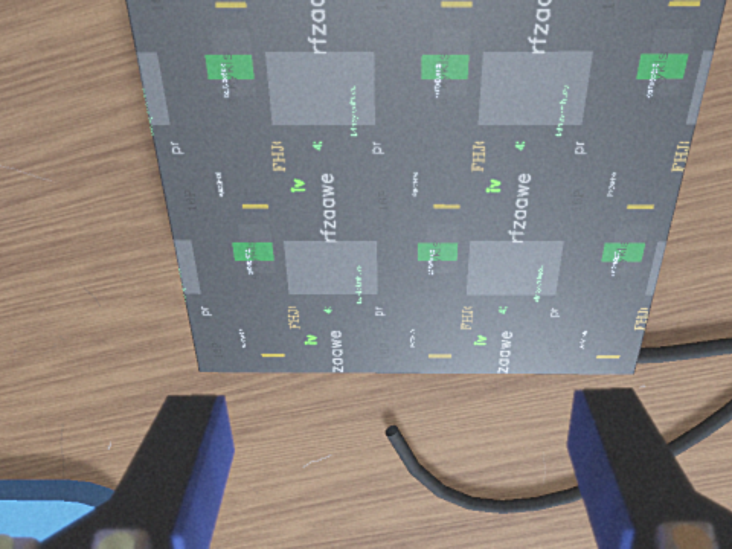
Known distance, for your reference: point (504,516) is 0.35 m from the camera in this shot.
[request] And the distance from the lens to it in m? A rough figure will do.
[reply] 0.35 m
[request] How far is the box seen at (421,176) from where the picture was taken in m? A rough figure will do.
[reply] ~0.21 m
